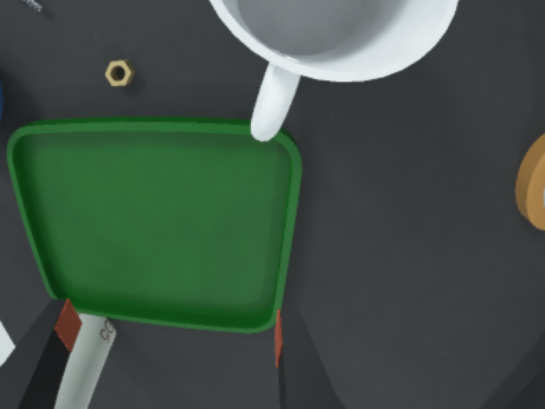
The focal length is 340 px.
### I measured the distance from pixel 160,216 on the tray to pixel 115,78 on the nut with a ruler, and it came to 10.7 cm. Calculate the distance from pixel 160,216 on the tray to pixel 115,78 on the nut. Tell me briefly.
It comes to 10.7 cm.

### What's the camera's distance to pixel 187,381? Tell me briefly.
35.3 cm from the camera.

